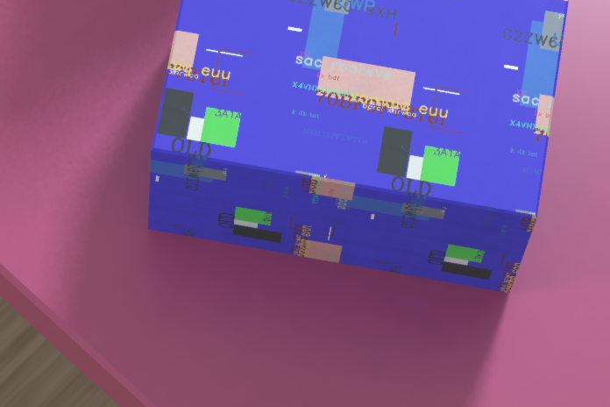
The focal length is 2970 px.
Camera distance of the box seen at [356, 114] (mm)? 930 mm
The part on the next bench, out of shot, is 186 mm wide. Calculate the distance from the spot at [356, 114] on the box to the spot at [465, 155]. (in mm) 37 mm
